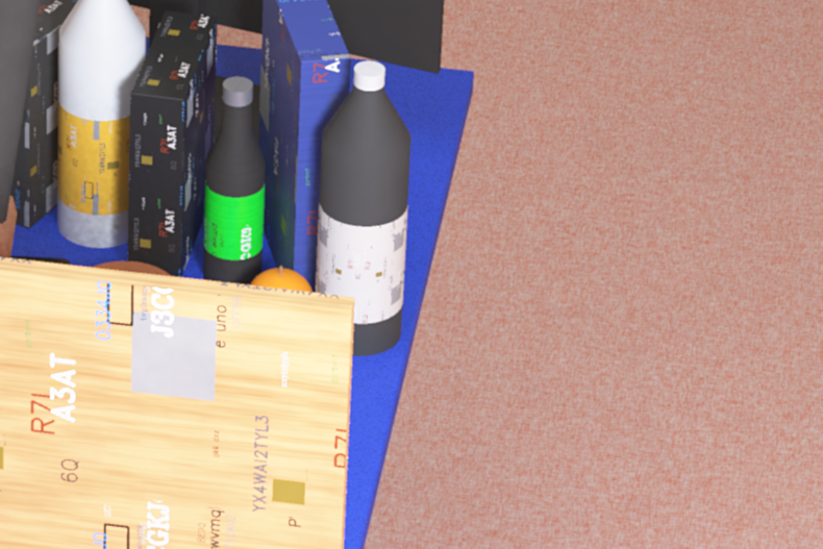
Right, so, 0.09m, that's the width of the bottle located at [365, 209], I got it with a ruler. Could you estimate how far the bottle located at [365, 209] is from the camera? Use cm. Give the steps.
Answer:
Physical span ≈ 9.0 cm (given)
Endpoints: (319, 206), (407, 210)
Apparent span = sqrt((407 - 319)^2 + (210 - 206)^2) = 88 px
Focal length ≈ 5130 px
Depth = focal length * physical span / apparent span = 5130 * 9.0 / 88 = 524.7 cm
